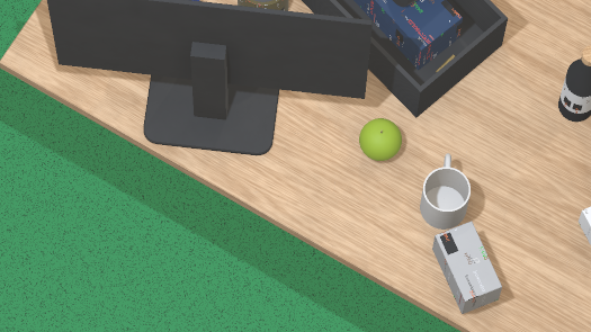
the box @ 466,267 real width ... 0.08 m.
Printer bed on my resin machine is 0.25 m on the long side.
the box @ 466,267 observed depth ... 4.38 m.
